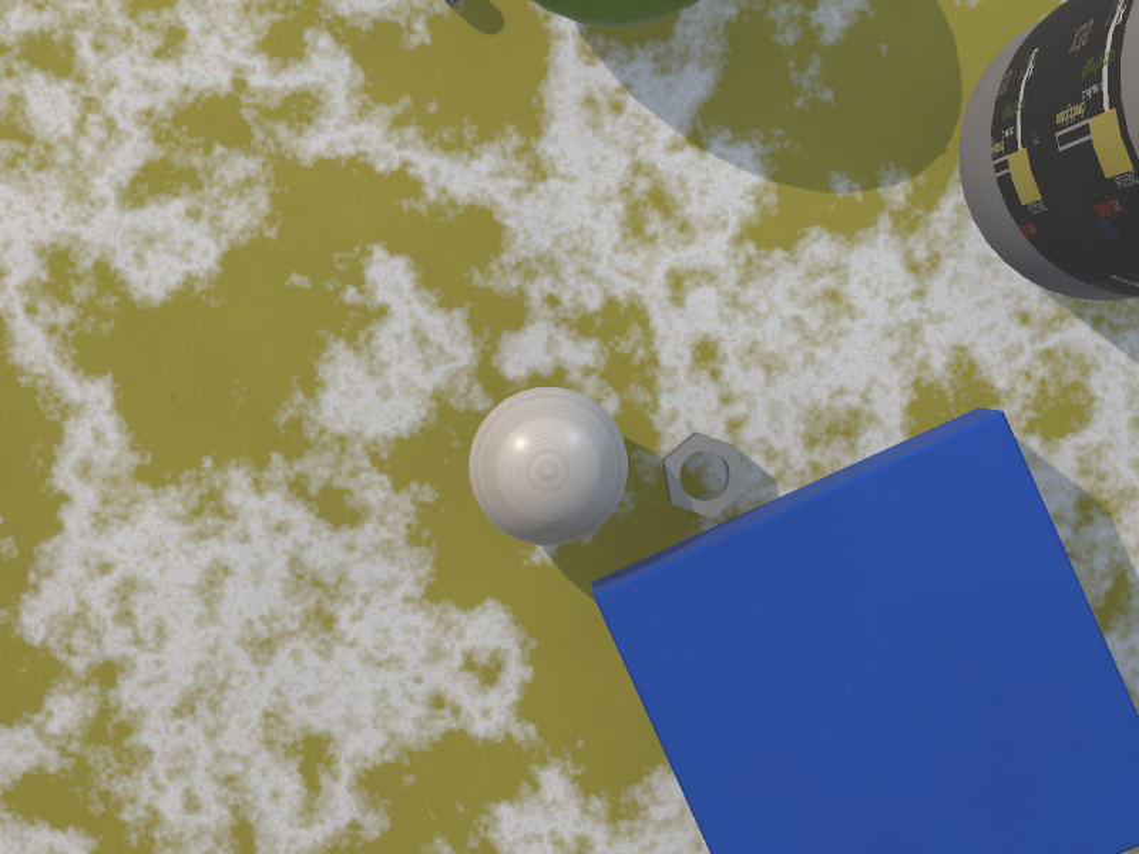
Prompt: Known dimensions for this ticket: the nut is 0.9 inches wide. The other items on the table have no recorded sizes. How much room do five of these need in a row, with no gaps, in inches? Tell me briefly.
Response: Going by the figure you gave, it's 4.5 inches.

